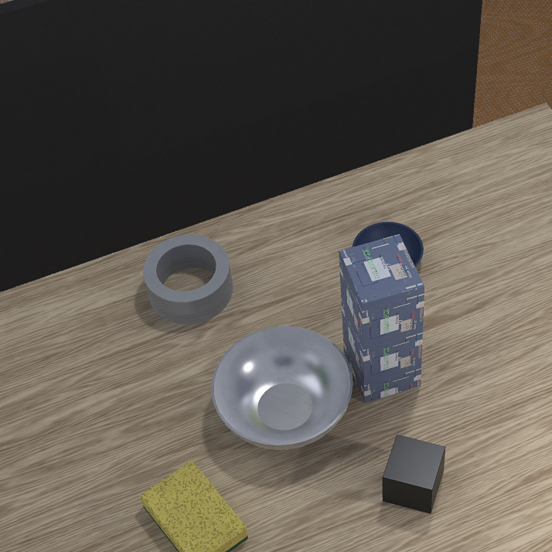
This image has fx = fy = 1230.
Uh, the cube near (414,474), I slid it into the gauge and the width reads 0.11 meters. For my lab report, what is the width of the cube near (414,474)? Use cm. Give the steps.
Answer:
Physical size = 11.0 cm (given)
Answer: 11.0 cm
